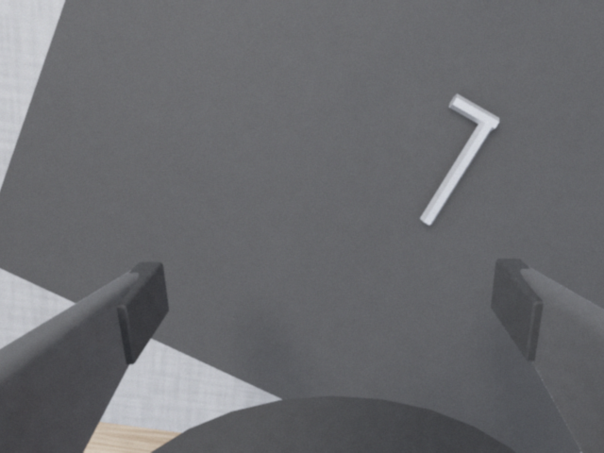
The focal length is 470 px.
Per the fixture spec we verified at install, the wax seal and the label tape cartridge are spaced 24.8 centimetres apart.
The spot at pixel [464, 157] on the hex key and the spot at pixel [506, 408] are 13.8 centimetres apart.
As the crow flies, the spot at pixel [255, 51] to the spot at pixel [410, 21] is 6.4 centimetres.
